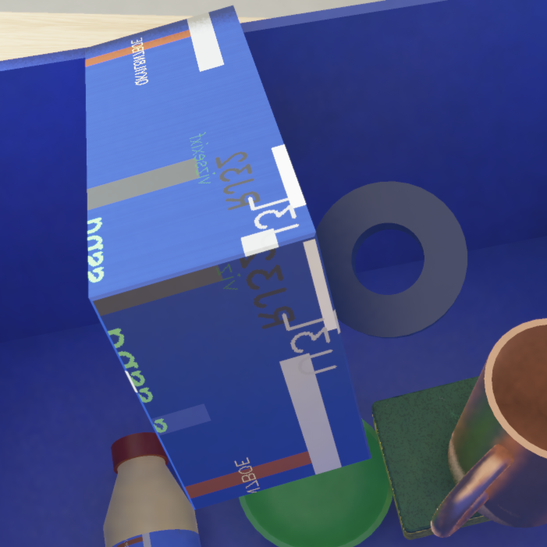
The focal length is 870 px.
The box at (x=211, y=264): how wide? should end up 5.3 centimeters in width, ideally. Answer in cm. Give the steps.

Depth ≈ 24.5 cm
Opposite edges: (89, 293), (314, 228)
Size in pixels = √((314 - 89)² + (293 - 228)²) = 234 px
Real size = depth × size in pixels / focal length = 24.5 × 234 / 870 = 6.6 cm
